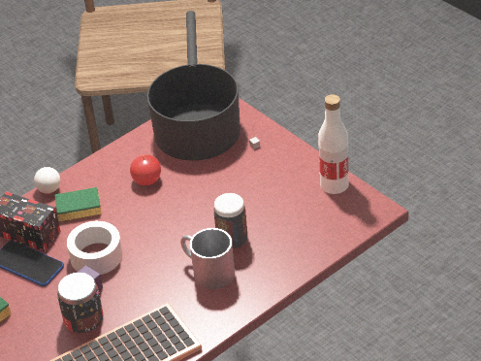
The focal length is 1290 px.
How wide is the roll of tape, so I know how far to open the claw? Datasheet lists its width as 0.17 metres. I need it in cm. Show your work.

Physical span = 17.0 cm (given)
Answer: 17.0 cm
